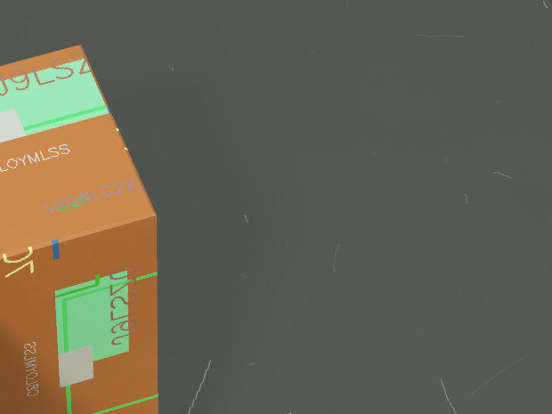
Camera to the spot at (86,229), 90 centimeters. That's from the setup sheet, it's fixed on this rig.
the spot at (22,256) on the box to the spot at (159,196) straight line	29 centimeters
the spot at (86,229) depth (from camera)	90 centimeters
